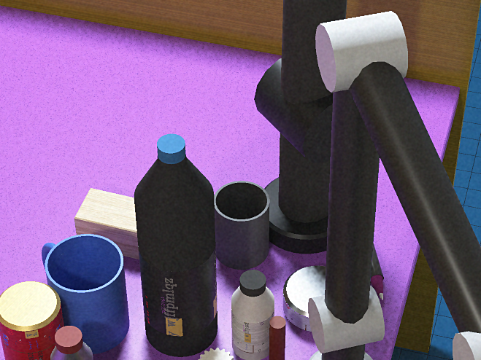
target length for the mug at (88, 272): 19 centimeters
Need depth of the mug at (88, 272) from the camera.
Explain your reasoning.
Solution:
Physical size ≈ 14.3 cm
Edges: (77, 234), (103, 351)
Size in pixels = √((103 − 77)² + (351 − 234)²) = 120 px
Focal length ≈ 1430 px
Distance from the camera = focal length × physical size ÷ size in pixels = 1430 × 14.3 ÷ 120 = 170.4 cm
